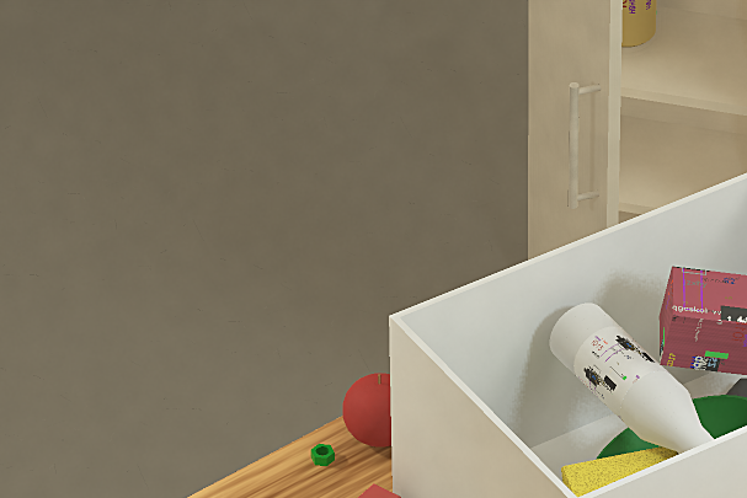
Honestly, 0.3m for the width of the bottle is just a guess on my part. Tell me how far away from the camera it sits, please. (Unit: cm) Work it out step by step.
Physical size ~ 6.0 cm
Endpoints: (608, 408), (655, 359)
Size in the image = sqrt((655 - 608)**2 + (408 - 359)**2) = 68 px
Focal length ~ 4870 px
Depth = focal length * physical size / size in the image = 4870 * 6.0 / 68 = 429.7 cm
